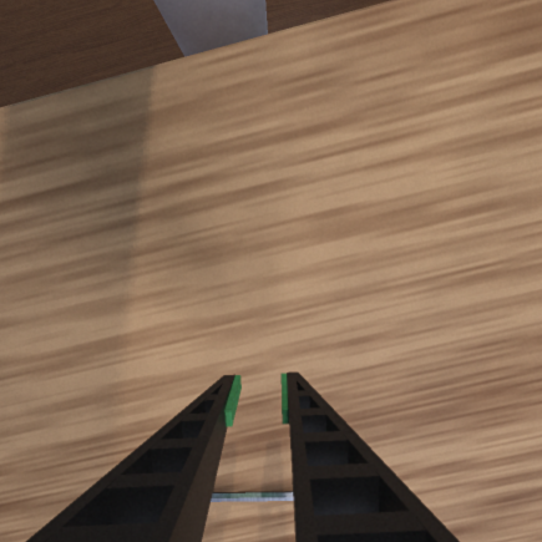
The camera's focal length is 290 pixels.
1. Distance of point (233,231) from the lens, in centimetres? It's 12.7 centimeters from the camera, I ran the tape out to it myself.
Along the camera's viewing axis, point (233,231) is 12.7 centimeters out.
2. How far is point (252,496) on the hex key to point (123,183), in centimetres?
A string stretched from point (252,496) on the hex key to point (123,183) would measure 15.7 centimeters.
